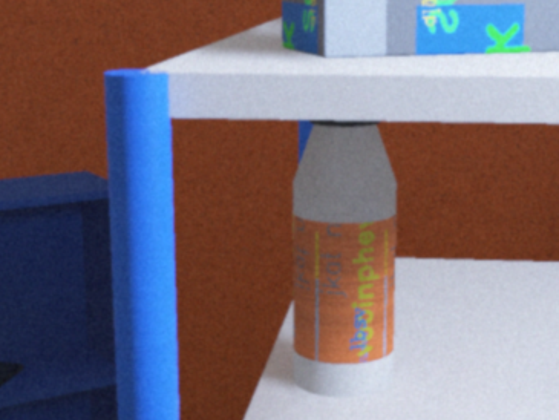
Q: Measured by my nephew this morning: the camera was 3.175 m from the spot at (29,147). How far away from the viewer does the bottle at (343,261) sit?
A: 0.471 m
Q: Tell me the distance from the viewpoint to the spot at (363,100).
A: 0.277 m
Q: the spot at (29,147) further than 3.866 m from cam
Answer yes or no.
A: No
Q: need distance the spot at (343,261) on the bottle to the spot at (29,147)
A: 2.803 m
